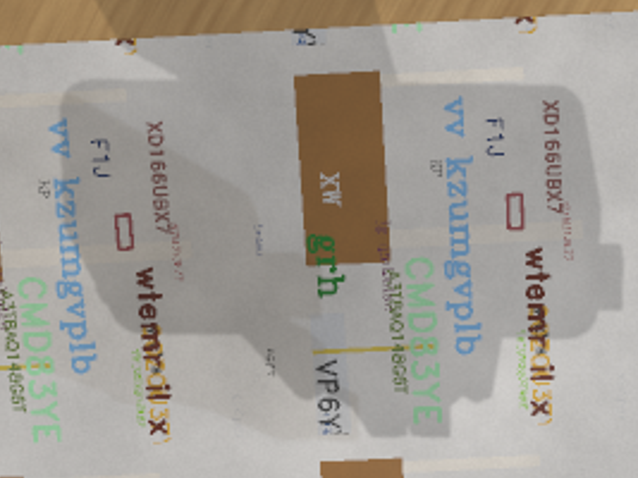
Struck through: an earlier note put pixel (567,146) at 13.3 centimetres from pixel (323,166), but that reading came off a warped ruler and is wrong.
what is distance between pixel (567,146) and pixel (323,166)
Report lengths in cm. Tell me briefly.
6.8 centimetres or so.
